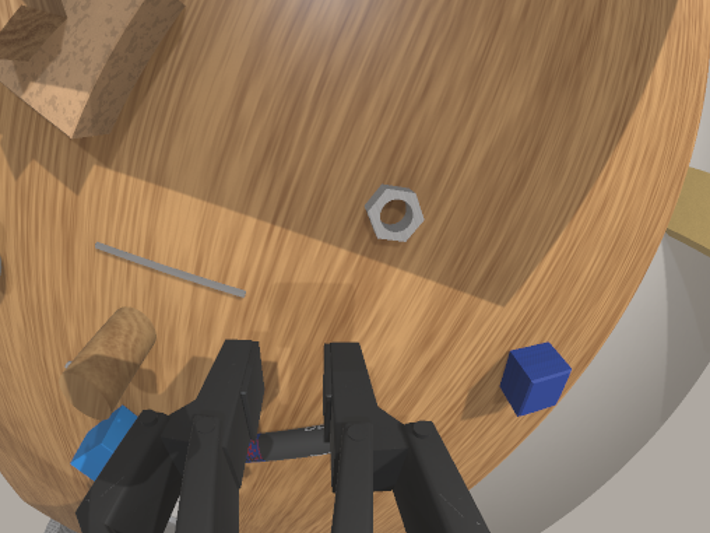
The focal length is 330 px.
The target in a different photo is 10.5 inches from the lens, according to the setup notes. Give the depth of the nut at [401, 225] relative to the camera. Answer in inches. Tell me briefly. About 5 inches from the camera.
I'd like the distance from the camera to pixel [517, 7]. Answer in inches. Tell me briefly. Roughly 3.8 inches from the viewpoint.
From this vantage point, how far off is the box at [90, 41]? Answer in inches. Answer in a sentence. It's about 2.5 inches away.
